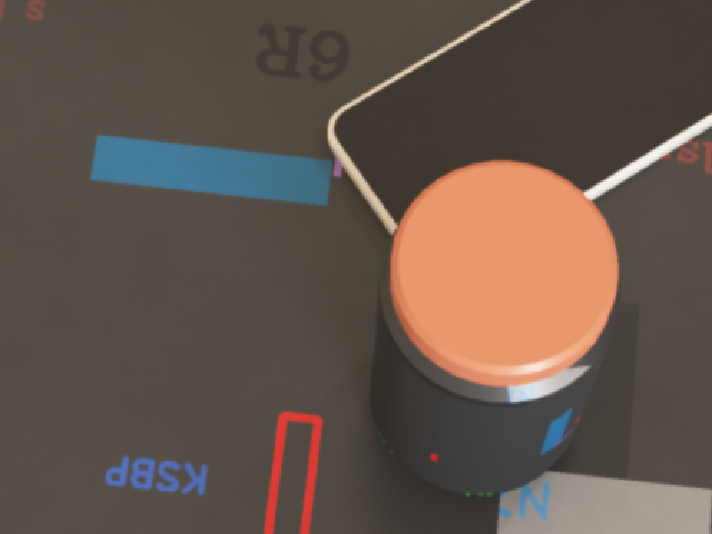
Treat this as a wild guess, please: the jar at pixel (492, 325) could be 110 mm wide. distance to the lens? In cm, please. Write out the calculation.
Actual size ~ 7.0 cm
Edges: (379, 291), (599, 364)
Size in pixels = sqrt((599 - 379)**2 + (364 - 291)**2) = 232 px
Focal length ~ 2410 px
Depth = focal length * actual size / size in pixels = 2410 * 7.0 / 232 = 72.7 cm
